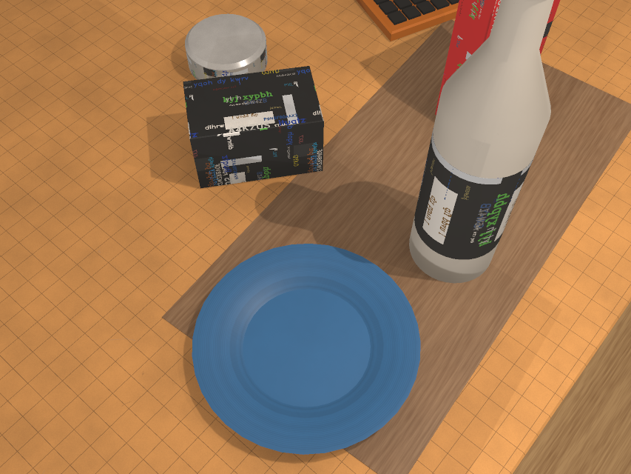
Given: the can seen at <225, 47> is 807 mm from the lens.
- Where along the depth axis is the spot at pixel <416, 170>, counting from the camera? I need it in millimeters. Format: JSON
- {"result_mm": 759}
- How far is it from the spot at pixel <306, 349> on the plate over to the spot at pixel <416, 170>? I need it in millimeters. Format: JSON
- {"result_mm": 240}
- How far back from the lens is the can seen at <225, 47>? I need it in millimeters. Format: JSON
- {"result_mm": 807}
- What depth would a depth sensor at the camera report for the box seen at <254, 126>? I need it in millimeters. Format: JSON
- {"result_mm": 686}
